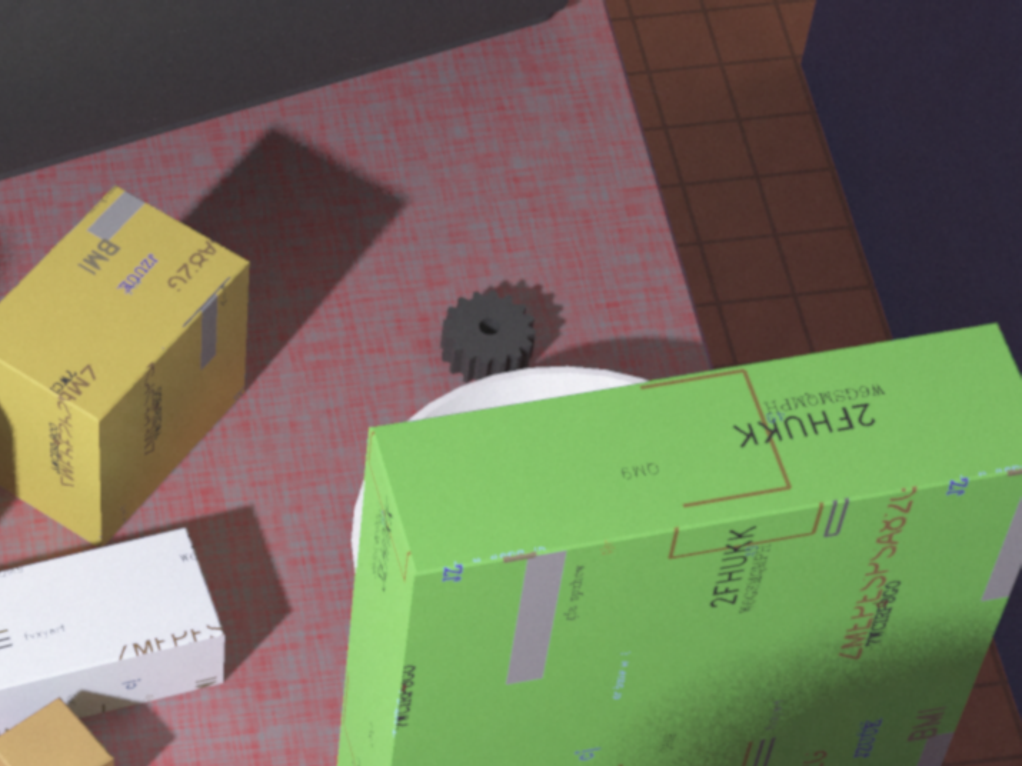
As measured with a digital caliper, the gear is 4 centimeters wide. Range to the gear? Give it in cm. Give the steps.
Actual span = 4.0 cm (your figure)
Endpoints: (441, 340), (533, 330)
Span in pixels = √((533 - 441)² + (340 - 330)²) = 93 px
Focal length ≈ 3230 px
Distance from the camera = focal length × actual span / span in pixels = 3230 × 4.0 / 93 = 138.9 cm
